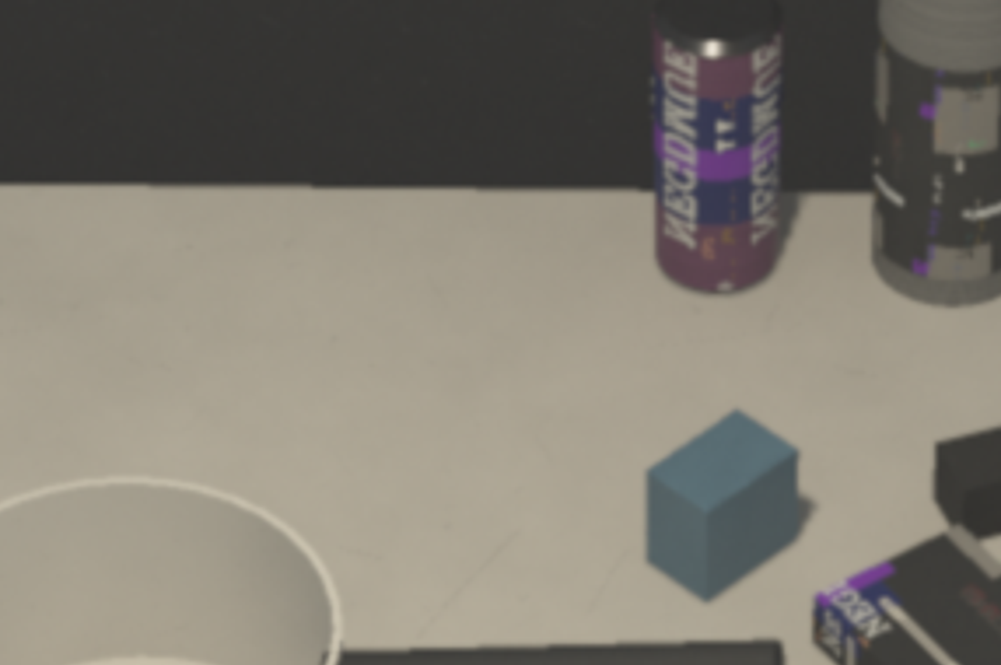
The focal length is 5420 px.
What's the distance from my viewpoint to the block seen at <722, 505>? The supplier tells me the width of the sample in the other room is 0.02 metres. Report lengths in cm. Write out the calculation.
Actual span ~ 7.6 cm
Edges: (645, 558), (797, 451)
Apparent span = sqrt((797 - 645)**2 + (558 - 451)**2) = 186 px
Distance from the camera = focal length * actual span / apparent span = 5420 * 7.6 / 186 = 221.5 cm
